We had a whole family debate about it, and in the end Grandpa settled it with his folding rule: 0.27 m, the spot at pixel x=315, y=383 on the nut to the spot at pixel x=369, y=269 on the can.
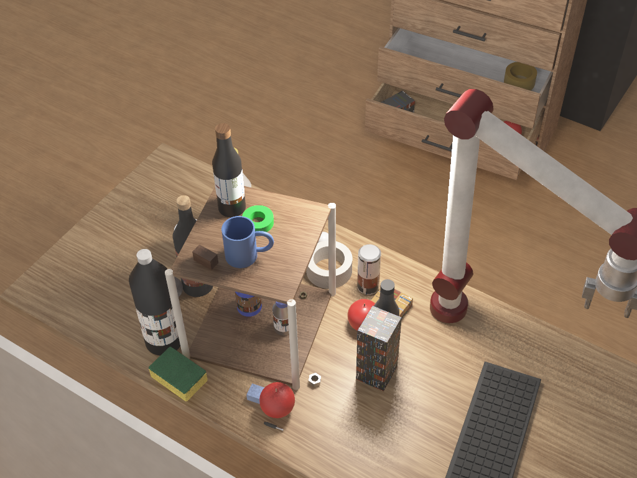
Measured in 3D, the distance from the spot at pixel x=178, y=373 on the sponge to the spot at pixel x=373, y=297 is 0.45 m.
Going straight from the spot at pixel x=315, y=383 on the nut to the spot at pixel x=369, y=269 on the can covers 0.27 m.
